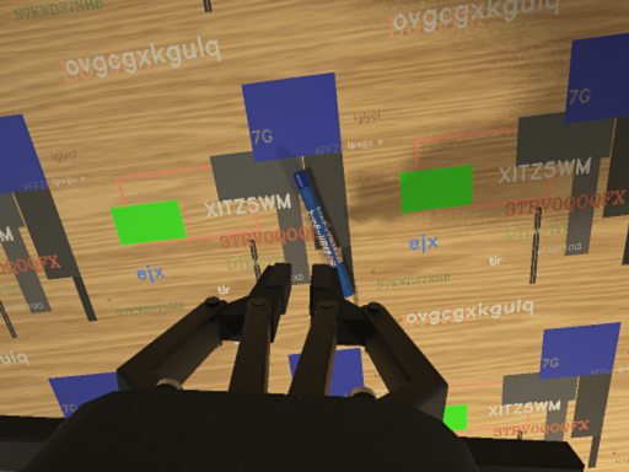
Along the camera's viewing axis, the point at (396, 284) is 22.3 centimetres out.
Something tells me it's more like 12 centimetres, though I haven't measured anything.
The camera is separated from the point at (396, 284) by 22.3 centimetres.
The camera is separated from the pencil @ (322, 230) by 20.4 centimetres.
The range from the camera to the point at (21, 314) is 23.1 centimetres.
